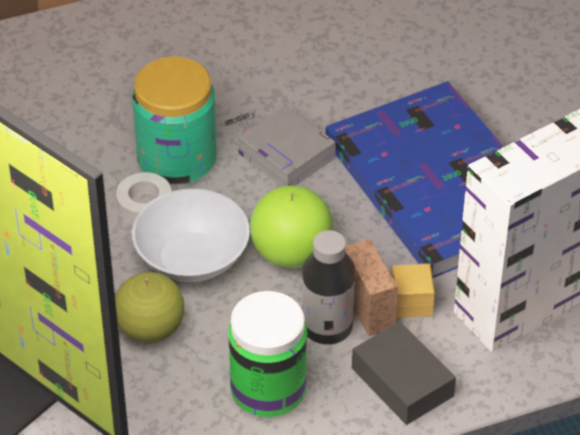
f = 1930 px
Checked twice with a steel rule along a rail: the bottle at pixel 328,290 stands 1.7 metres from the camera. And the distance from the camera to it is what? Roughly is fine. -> You said it's 1.7 metres.
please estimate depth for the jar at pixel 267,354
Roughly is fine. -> It's 1.6 metres away.
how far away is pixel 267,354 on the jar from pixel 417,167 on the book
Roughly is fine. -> Straight line: 0.3 metres.
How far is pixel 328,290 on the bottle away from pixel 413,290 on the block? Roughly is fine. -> Straight line: 0.1 metres.
